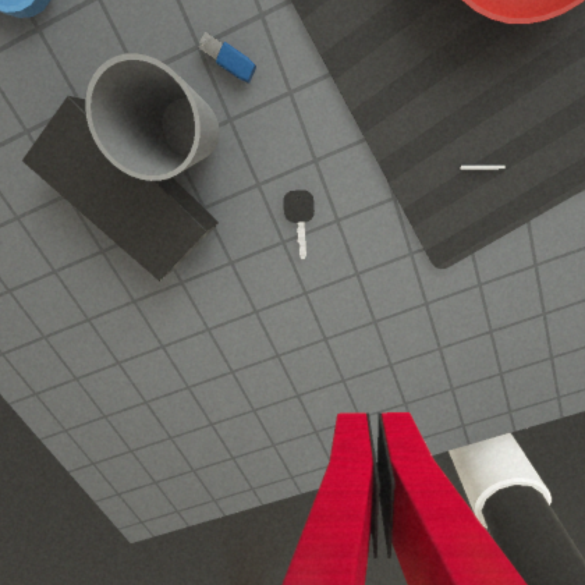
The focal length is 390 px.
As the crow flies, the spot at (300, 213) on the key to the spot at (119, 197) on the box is 144 mm.
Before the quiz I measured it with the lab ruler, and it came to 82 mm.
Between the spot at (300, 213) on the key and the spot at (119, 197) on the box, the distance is 82 mm.
